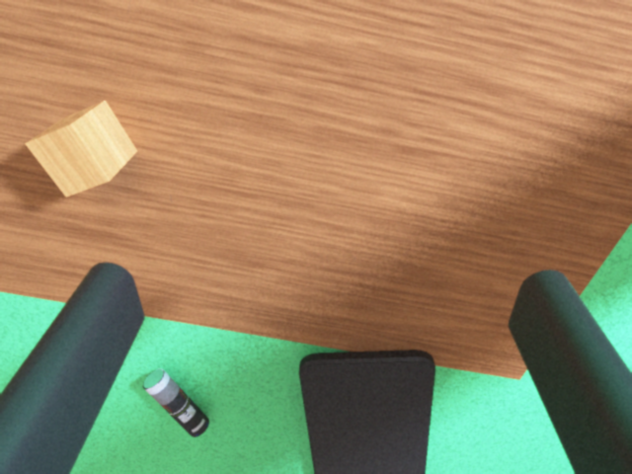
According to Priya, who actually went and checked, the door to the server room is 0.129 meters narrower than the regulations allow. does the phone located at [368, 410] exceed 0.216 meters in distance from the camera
yes
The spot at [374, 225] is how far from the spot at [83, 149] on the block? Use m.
0.121 meters
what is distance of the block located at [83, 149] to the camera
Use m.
0.157 meters
